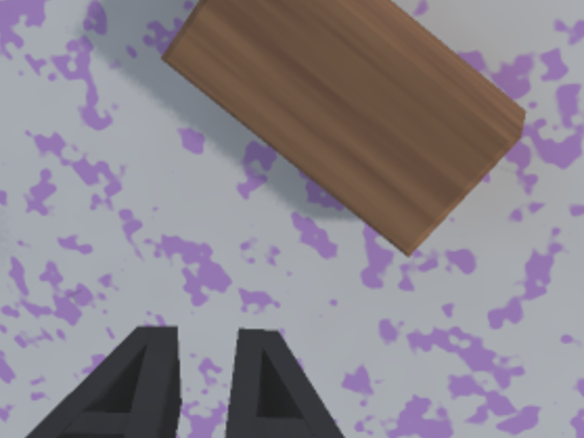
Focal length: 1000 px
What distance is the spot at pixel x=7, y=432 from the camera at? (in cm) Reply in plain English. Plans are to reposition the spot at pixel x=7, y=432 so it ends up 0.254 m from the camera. It's 20.3 cm away.
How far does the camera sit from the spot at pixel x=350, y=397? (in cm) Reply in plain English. Approximately 17.8 cm.
